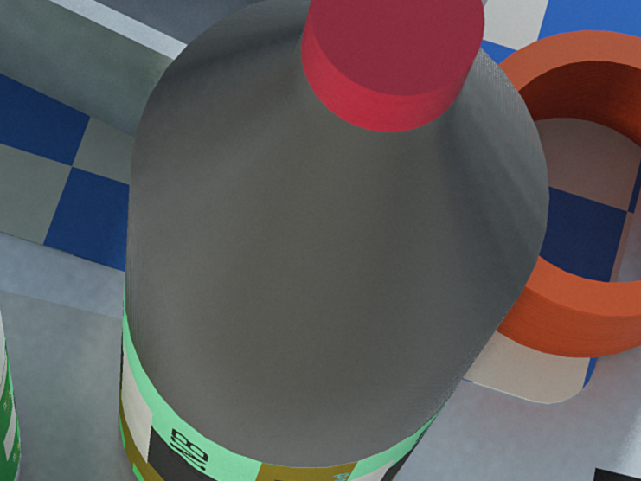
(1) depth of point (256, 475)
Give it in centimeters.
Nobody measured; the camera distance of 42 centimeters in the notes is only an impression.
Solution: ~47 centimeters
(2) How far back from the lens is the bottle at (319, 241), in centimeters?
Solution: ~35.9 centimeters
